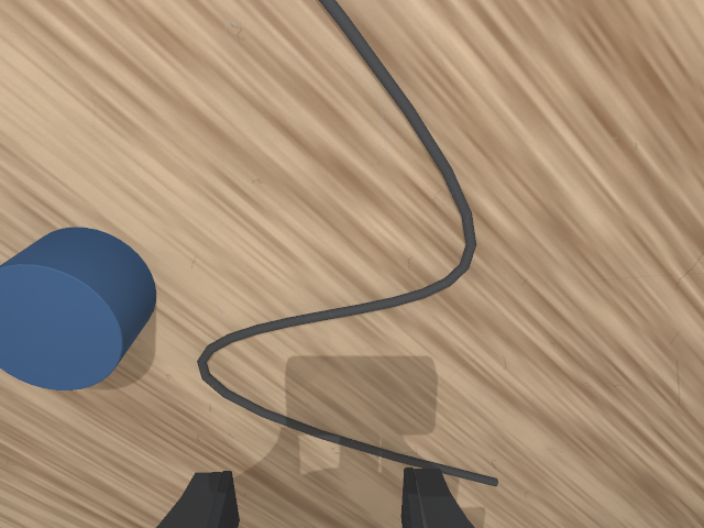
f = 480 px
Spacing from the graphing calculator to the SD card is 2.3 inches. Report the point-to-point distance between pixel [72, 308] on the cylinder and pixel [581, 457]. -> 11 inches
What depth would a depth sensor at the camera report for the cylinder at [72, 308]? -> 7.6 inches
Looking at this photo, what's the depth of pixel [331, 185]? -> 8.4 inches
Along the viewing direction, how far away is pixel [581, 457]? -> 11.2 inches
